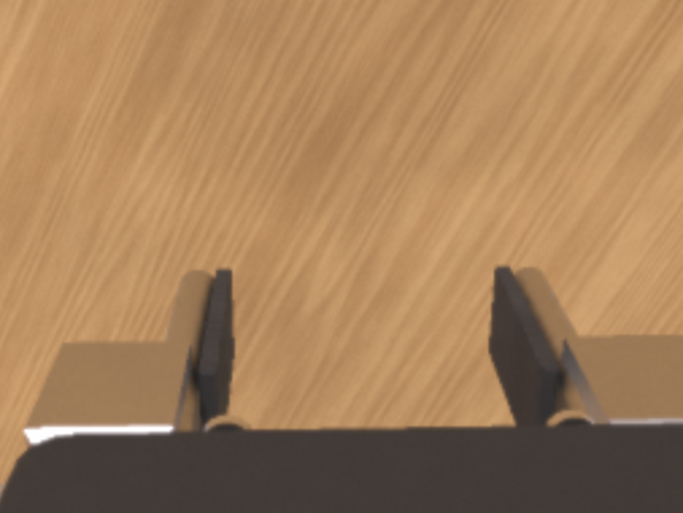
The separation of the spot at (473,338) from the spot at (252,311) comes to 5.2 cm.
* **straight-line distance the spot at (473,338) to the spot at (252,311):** 5.2 cm
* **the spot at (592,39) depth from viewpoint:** 18.1 cm
